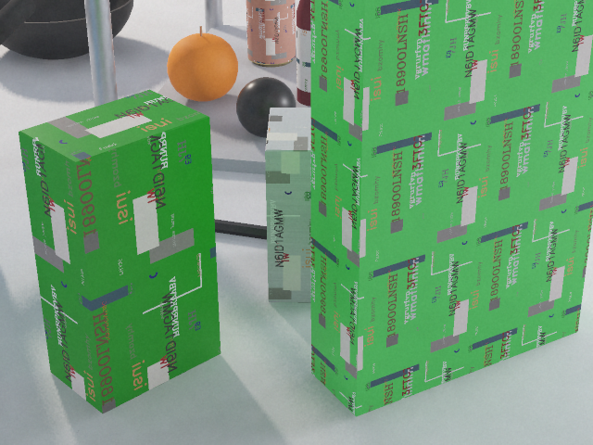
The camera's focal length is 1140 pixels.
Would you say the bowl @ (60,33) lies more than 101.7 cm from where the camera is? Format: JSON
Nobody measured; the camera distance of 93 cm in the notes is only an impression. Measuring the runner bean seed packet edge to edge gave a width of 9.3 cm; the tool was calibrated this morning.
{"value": true}
